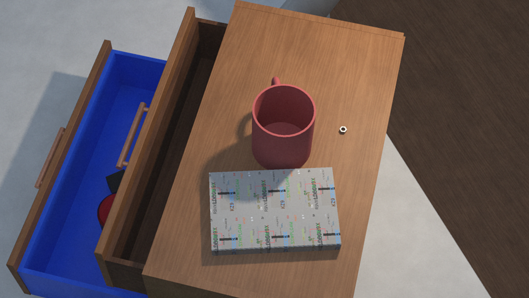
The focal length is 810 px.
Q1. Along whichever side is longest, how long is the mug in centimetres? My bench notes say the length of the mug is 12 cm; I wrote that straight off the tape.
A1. 12

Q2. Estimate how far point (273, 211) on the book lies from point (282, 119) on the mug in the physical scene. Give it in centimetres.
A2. 15.6

